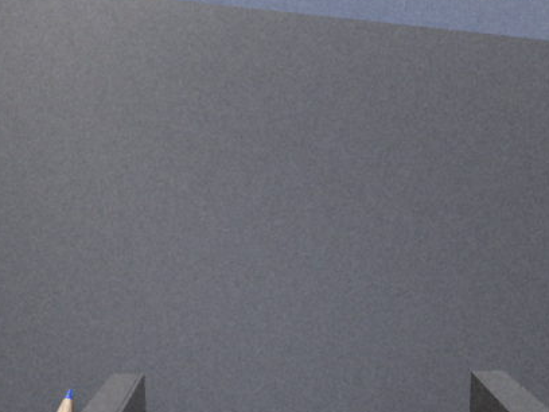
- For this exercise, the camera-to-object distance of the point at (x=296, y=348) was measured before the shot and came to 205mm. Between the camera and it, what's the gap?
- 205mm
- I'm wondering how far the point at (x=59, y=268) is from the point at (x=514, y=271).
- 267mm
